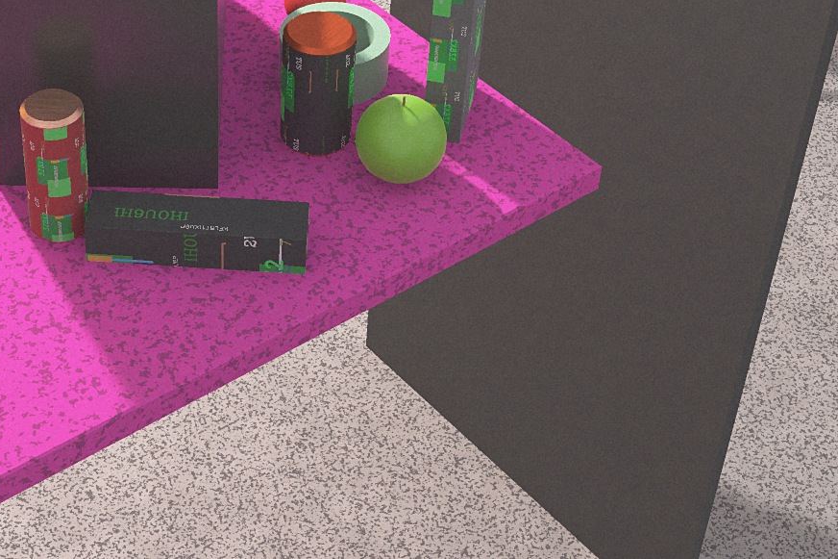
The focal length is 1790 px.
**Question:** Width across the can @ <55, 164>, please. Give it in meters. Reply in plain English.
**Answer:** The width across the can @ <55, 164> works out to 0.05 m.

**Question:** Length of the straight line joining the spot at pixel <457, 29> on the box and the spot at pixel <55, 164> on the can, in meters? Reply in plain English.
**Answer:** Going straight from the spot at pixel <457, 29> on the box to the spot at pixel <55, 164> on the can covers 0.38 m.

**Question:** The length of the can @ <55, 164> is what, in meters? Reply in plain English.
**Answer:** The true length of the can @ <55, 164>, not its pixel size, is 0.14 m.

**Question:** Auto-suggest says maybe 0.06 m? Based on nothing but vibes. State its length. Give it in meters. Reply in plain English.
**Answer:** The longest visible dimension of the can @ <55, 164> is 0.14 m.

